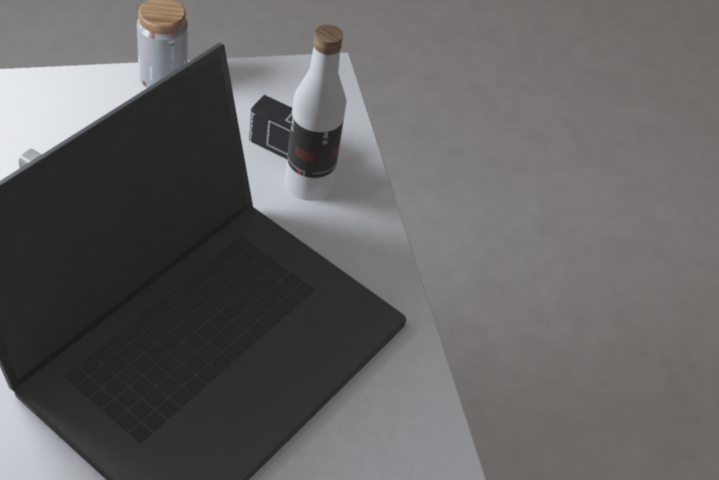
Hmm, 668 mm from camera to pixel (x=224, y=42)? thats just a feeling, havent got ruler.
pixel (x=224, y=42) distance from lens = 2841 mm.
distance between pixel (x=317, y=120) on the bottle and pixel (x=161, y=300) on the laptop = 262 mm.
